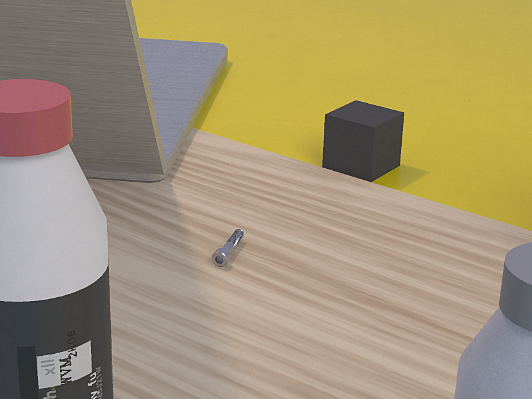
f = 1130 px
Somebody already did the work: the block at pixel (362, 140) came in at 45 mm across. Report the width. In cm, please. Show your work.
Actual span ≈ 4.5 cm (as stated)
No estimate is needed, so the answer is 4.5 cm.
